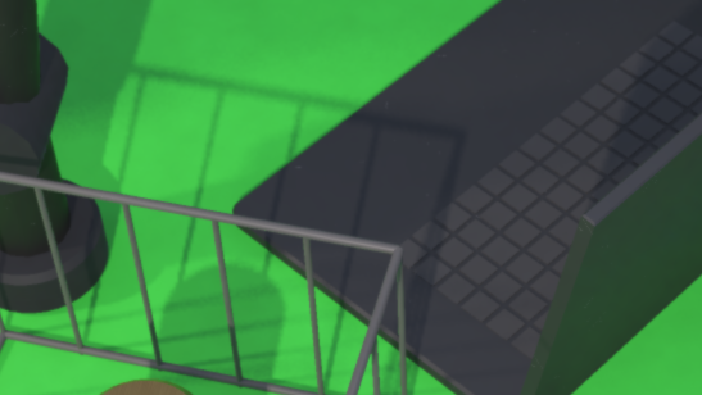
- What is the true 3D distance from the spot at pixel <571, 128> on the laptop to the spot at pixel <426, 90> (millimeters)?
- My estimate is 96 mm.
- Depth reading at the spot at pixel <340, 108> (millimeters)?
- Maybe 1177 mm.
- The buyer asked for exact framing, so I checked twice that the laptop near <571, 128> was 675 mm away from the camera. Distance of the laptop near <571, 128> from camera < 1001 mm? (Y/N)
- Y
